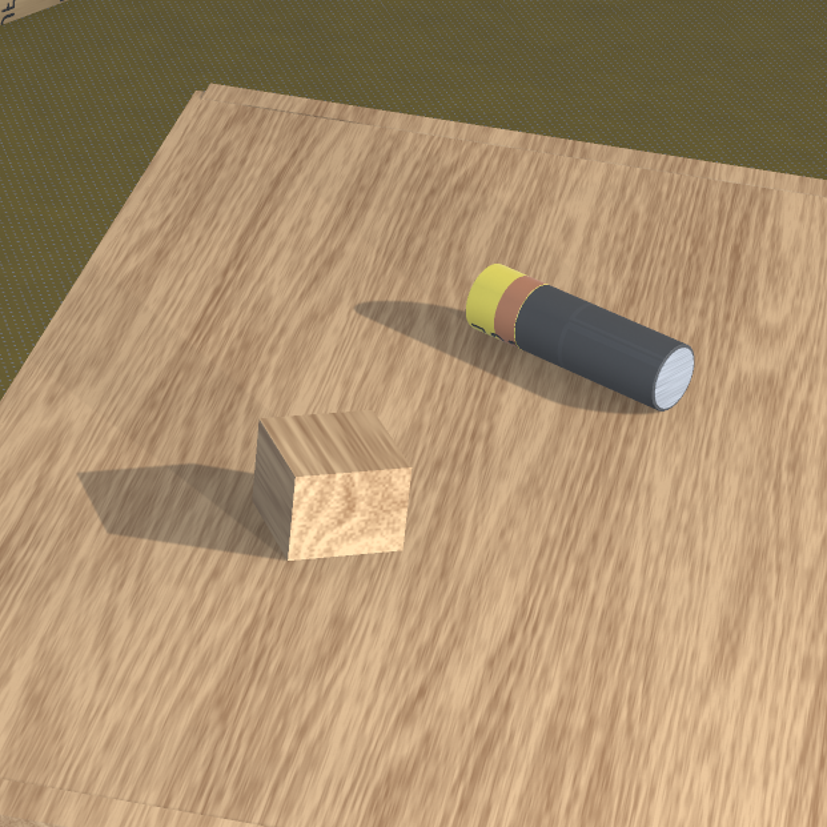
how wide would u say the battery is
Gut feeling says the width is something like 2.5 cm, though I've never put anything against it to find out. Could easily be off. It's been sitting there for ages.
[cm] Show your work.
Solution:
Depth ≈ 98.4 cm
Endpoints: (565, 368), (593, 305)
Apparent span = √((593 - 565)² + (368 - 305)²) = 69 px
Focal length ≈ 3350 px
Real span = depth · apparent span / focal length = 98.4 · 69 / 3350 = 2.0 cm
